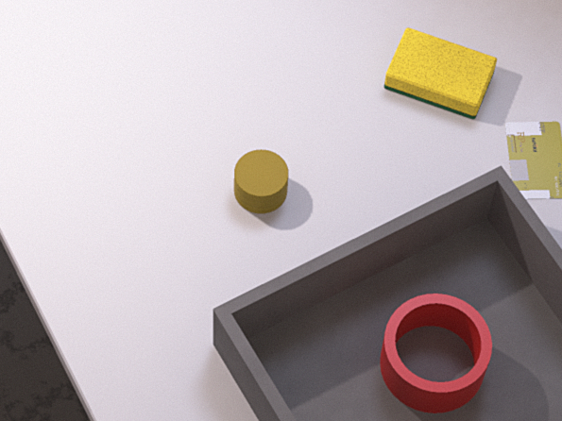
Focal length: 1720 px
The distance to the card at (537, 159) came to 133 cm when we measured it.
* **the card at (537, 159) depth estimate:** 133 cm
